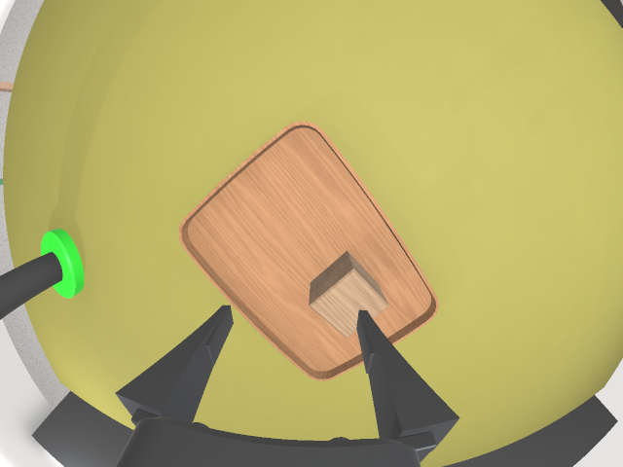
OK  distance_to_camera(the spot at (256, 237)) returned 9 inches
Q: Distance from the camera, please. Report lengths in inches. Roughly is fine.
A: 9
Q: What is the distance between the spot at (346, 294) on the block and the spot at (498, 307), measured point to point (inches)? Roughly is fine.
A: 9
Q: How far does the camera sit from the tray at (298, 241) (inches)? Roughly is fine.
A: 9
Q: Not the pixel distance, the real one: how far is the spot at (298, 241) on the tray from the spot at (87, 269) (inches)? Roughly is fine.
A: 13
